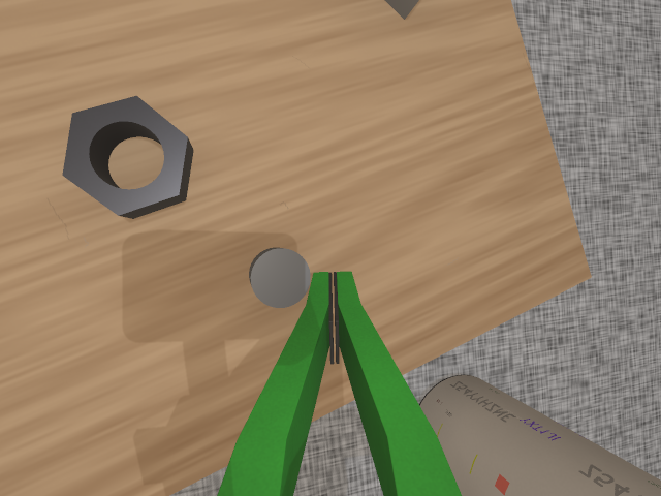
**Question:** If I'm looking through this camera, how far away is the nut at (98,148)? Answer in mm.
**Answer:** 136

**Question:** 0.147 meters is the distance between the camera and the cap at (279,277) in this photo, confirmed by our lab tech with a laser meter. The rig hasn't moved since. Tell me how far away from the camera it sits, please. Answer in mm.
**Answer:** 147

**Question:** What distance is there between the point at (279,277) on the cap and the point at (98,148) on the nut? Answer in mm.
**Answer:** 84

